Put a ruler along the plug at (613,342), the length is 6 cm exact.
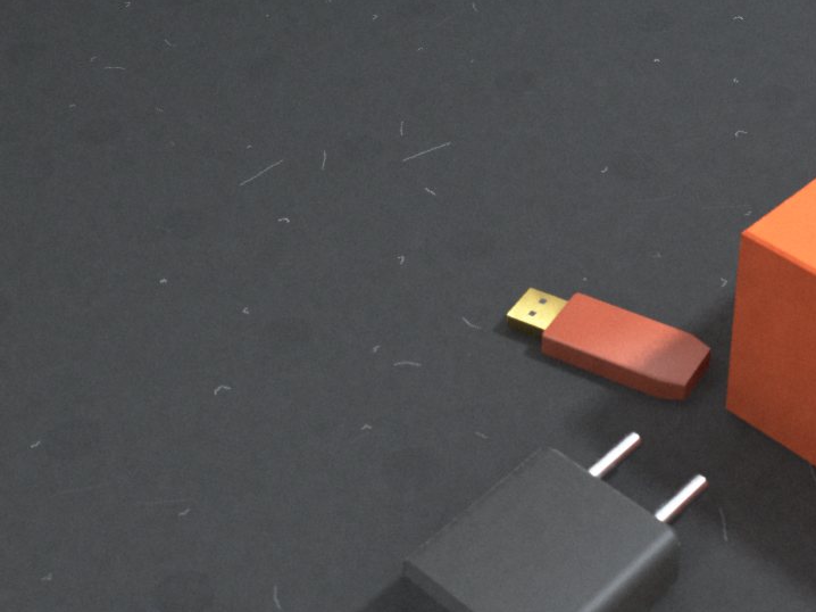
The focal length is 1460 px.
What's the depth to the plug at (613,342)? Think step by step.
Actual size ≈ 6.0 cm, as given
Opposite edges: (513, 307), (700, 375)
Size in pixels = sqrt((700 - 513)^2 + (375 - 307)^2) = 199 px
Distance = focal length * actual size / size in pixels = 1460 * 6.0 / 199 = 44.0 cm
